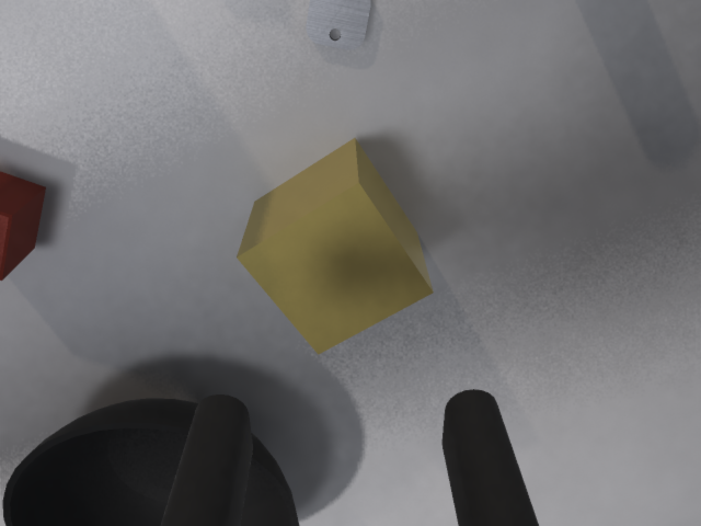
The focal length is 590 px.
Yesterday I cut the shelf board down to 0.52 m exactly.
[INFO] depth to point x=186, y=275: 0.252 m
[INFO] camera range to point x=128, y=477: 0.303 m
